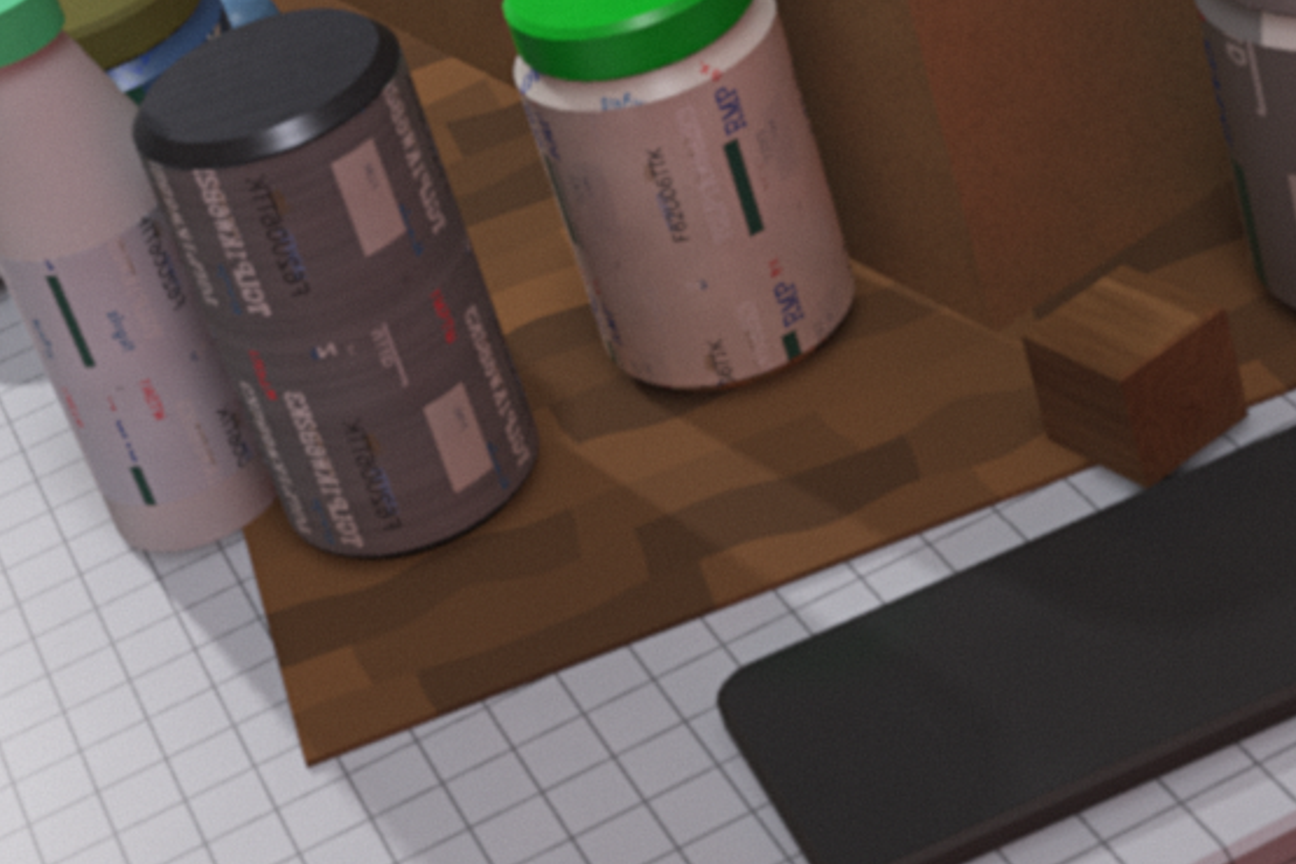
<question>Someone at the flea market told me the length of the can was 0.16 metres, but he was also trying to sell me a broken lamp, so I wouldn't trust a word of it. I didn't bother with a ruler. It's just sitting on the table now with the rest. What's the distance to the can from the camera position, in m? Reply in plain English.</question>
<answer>Along the camera's viewing axis, the can is 0.701 metres out.</answer>
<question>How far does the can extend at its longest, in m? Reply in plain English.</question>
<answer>Along its longest axis, the can measures 0.133 metres.</answer>
